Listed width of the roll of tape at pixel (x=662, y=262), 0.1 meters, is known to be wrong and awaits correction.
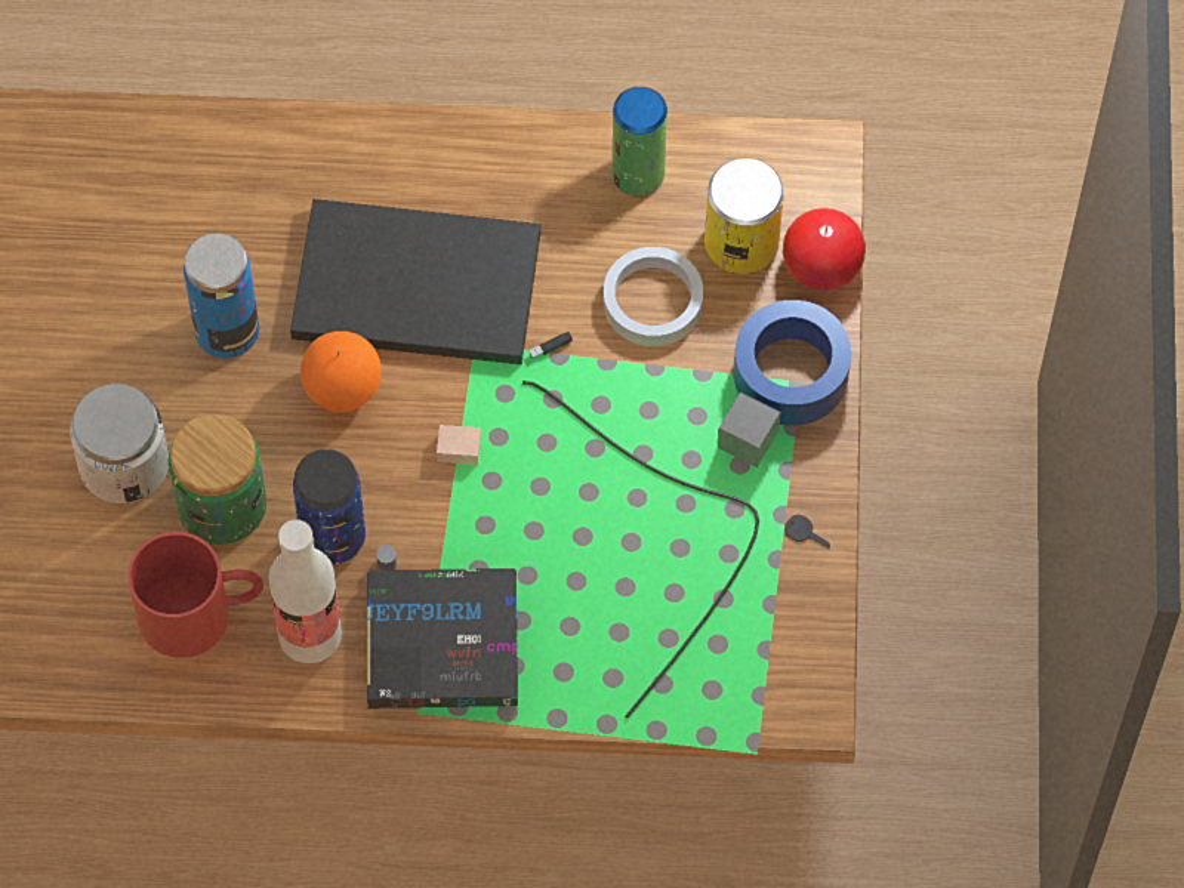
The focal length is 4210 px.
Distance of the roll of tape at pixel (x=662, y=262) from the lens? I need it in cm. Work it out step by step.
Actual span ≈ 9.5 cm
Edges: (604, 296), (702, 296)
Span in pixels = 702 − 604 = 98 px
Distance = focal length × actual span / span in pixels = 4210 × 9.5 / 98 = 408.1 cm
